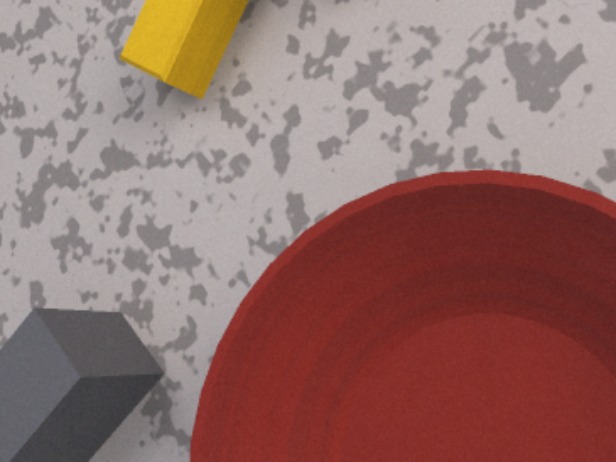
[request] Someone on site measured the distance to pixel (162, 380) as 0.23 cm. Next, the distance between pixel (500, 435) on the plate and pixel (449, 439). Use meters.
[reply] 0.013 meters
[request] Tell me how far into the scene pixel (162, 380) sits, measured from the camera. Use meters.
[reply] Roughly 0.234 meters. The 0.23 cm figure must have the wrong number or unit.
